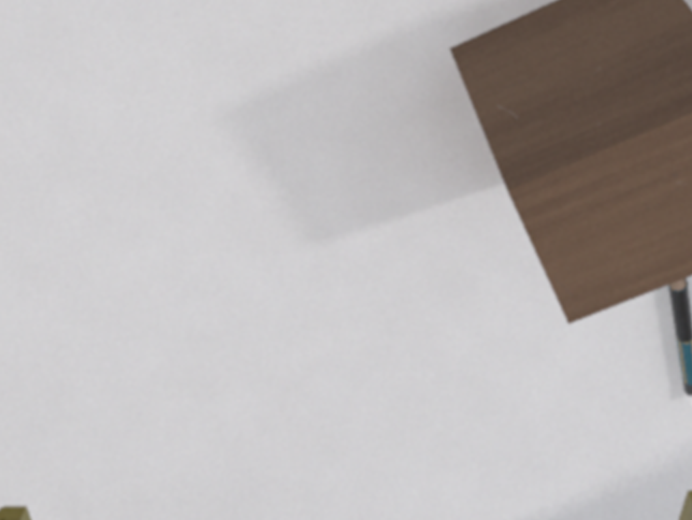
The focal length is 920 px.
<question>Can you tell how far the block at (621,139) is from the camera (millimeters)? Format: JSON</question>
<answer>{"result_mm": 214}</answer>
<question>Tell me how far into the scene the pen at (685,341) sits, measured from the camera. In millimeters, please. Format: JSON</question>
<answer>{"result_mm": 376}</answer>
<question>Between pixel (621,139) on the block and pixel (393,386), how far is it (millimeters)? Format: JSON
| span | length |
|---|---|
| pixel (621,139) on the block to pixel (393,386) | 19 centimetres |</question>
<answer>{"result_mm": 190}</answer>
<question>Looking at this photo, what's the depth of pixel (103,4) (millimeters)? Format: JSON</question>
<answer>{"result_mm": 234}</answer>
